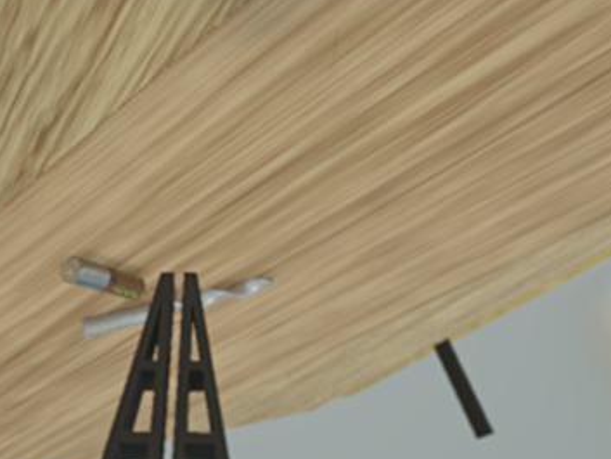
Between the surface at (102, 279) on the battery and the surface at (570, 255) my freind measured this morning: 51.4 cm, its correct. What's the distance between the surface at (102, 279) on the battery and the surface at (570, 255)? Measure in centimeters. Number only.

51.4

